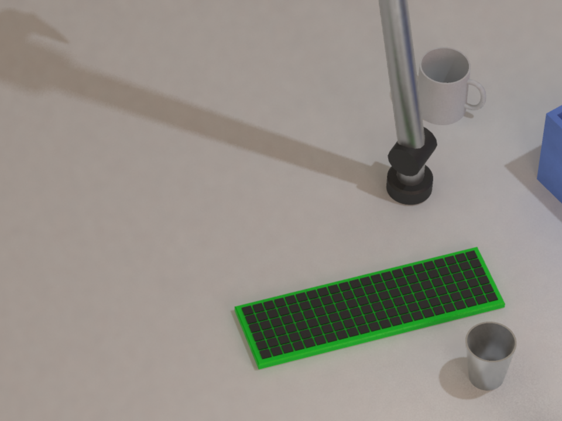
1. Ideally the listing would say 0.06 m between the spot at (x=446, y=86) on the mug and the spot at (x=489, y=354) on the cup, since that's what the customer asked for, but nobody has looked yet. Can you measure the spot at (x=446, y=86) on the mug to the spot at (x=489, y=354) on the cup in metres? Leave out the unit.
0.54
